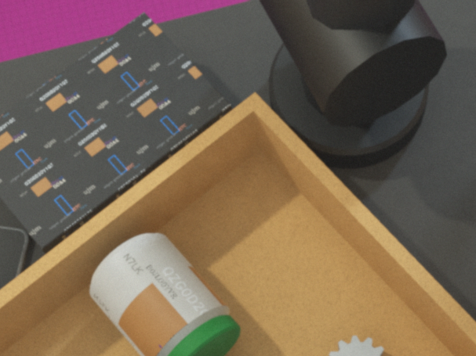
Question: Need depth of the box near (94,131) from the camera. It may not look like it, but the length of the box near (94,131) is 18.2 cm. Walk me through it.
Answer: Actual span ≈ 18.2 cm (your figure)
Edge pixels: (2, 200), (186, 57)
Span in the image = √((186 - 2)² + (200 - 57)²) = 233 px
Focal length ≈ 910 px
Distance = focal length · actual span / span in the image = 910 · 18.2 / 233 = 71.1 cm
